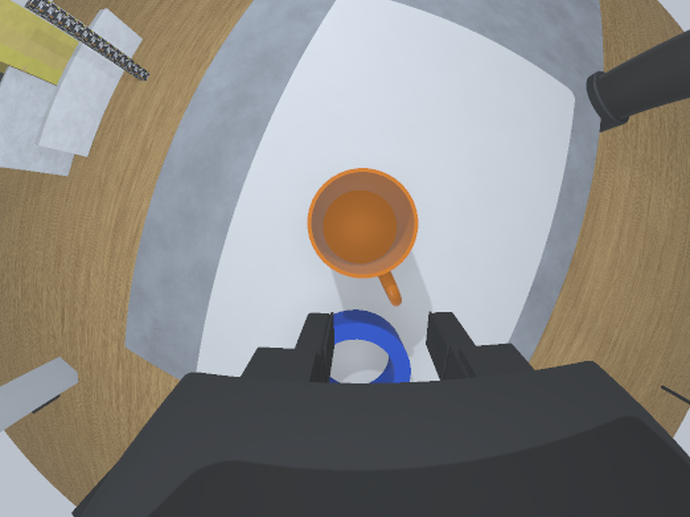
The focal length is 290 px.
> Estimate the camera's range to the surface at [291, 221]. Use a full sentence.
The z-distance from the camera to the surface at [291, 221] is 0.297 m.
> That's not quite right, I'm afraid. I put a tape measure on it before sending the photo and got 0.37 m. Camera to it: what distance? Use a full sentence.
The camera is separated from the surface at [291, 221] by 0.37 m.
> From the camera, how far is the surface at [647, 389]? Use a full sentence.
The surface at [647, 389] is at a depth of 1.559 m.
